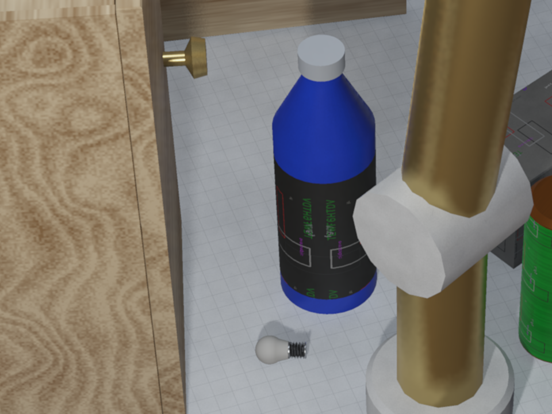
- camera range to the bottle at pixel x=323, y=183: 1.4 meters
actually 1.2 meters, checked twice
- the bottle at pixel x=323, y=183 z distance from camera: 1.2 meters
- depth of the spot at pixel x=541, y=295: 1.2 meters
